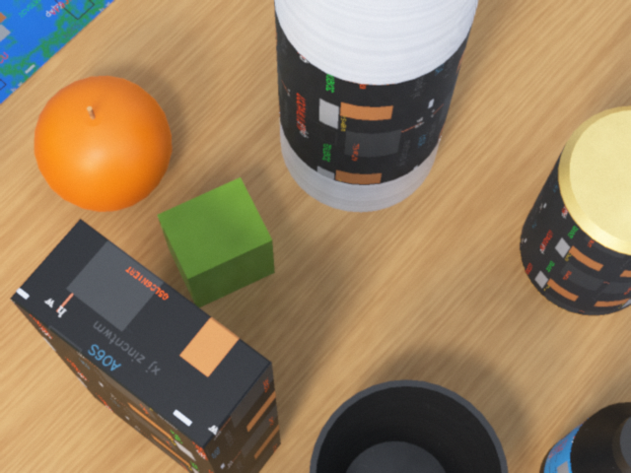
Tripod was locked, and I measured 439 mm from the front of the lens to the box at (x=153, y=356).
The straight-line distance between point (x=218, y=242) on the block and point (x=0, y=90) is 1026 mm.
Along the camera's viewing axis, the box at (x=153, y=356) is 439 mm out.
